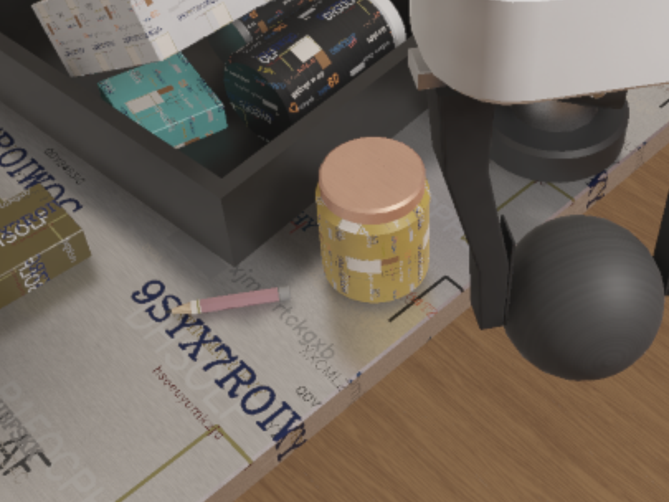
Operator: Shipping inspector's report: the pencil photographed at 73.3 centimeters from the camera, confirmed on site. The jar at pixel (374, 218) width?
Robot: about 7.4 centimeters
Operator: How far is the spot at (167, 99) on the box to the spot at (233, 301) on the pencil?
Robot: about 20.7 centimeters
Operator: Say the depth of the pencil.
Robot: 73.3 centimeters
